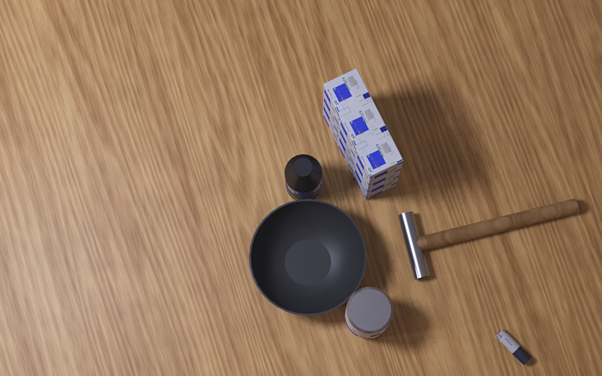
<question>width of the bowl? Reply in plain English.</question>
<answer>Probably around 0.19 m.</answer>
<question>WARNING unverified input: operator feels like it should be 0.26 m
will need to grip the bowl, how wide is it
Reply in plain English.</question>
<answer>It measures about 0.19 m.</answer>
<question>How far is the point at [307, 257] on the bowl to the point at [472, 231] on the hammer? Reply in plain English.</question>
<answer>Around 0.28 m.</answer>
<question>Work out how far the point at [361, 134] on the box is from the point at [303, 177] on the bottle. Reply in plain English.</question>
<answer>The distance is about 0.13 m.</answer>
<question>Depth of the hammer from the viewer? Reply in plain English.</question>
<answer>2.37 m, roughly.</answer>
